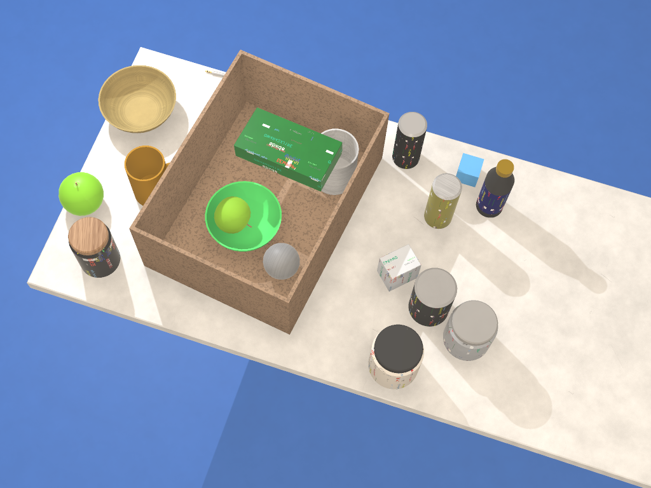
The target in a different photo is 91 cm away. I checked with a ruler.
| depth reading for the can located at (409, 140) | 177 cm. |
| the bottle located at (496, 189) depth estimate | 174 cm. |
